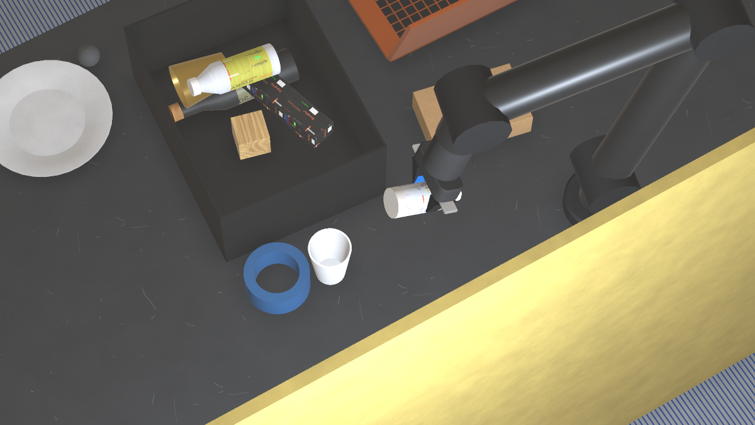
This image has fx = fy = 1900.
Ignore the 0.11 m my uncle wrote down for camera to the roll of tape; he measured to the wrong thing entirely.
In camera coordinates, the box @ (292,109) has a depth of 3.23 m.
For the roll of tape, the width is 0.11 m.
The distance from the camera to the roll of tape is 3.19 m.
